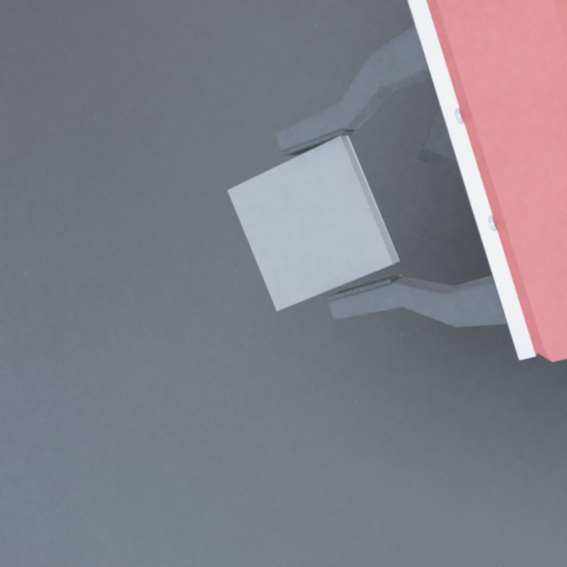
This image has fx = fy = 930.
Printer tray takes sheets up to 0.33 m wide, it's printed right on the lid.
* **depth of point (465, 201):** 1.31 m.
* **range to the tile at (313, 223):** 0.312 m.
